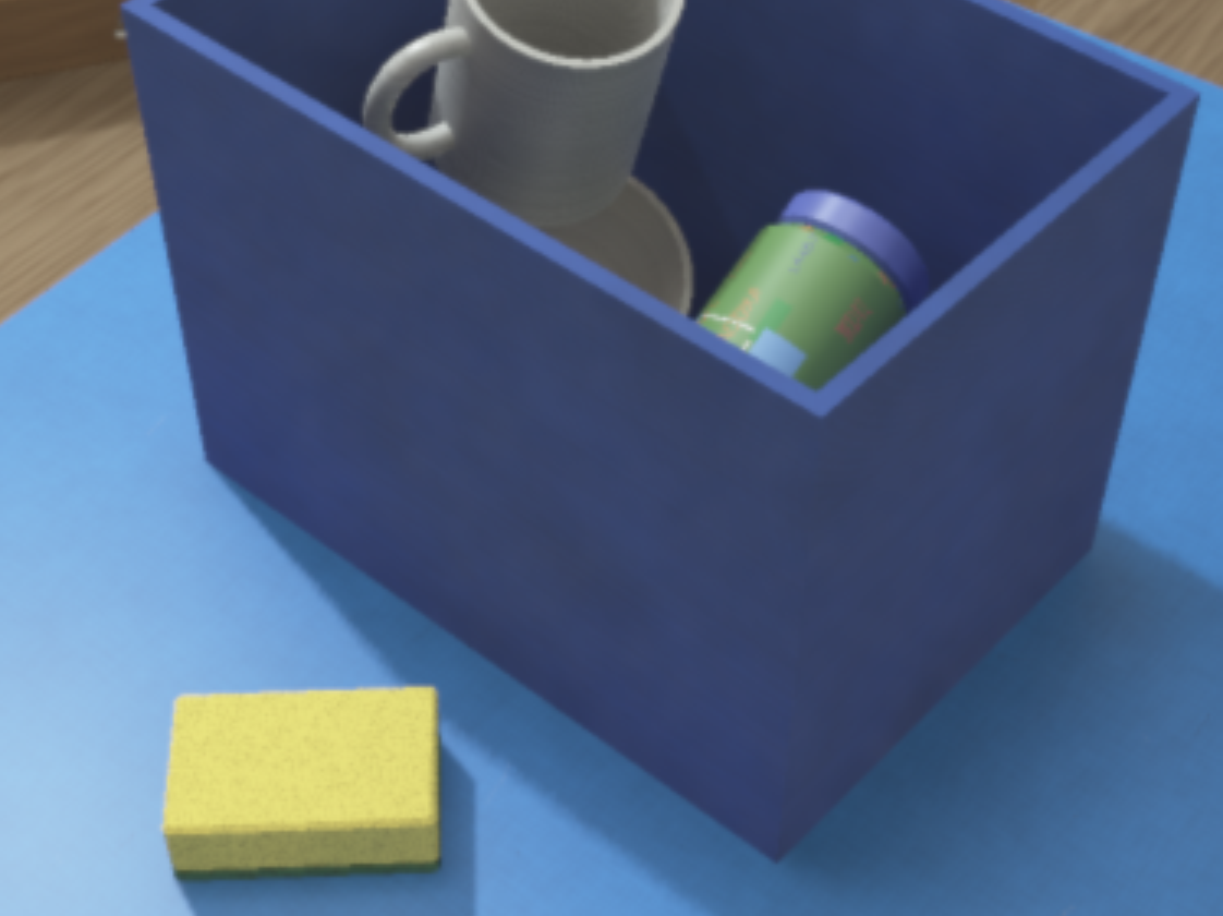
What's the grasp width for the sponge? Approx. 6.6 cm
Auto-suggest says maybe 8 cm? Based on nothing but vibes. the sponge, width Approx. 6.6 cm
